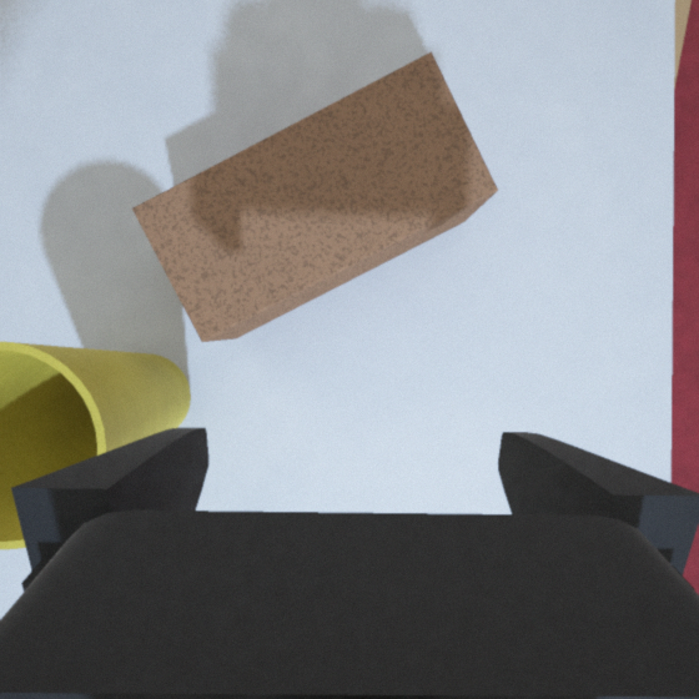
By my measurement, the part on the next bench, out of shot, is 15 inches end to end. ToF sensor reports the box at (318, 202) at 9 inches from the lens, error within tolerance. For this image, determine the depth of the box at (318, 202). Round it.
9 inches

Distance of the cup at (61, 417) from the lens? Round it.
roughly 10 inches

